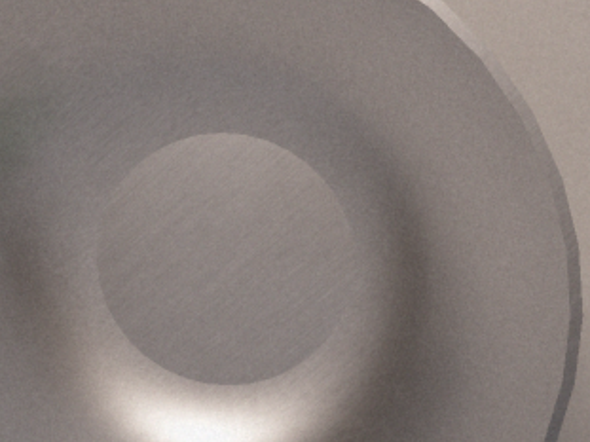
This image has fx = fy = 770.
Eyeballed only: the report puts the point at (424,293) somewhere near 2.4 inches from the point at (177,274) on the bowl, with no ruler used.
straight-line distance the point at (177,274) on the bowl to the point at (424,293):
3 inches
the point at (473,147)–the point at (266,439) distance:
4.4 inches
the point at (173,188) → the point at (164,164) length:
0.3 inches
